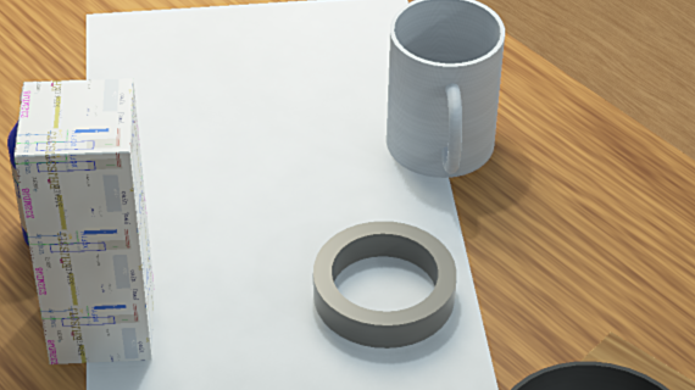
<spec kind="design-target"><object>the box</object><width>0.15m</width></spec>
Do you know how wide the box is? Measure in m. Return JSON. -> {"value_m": 0.077}
